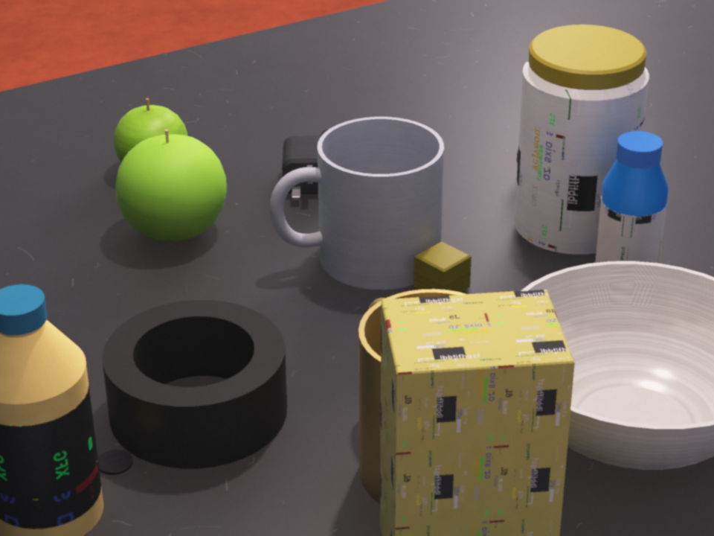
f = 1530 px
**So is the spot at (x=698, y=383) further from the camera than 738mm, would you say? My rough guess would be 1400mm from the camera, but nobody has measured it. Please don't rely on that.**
yes

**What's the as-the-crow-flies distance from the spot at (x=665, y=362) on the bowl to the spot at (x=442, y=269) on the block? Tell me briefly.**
Estimated: 168mm.

